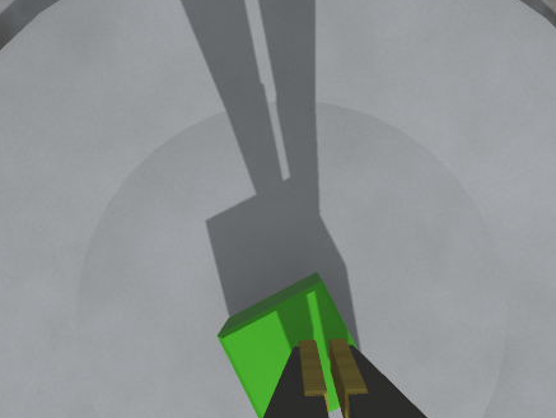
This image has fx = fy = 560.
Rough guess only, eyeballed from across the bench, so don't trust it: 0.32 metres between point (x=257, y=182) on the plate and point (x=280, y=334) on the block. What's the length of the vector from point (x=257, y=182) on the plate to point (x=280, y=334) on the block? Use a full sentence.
Measured in 3D, the distance from point (x=257, y=182) on the plate to point (x=280, y=334) on the block is 0.06 metres.
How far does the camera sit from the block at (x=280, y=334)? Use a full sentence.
The camera is separated from the block at (x=280, y=334) by 0.168 metres.
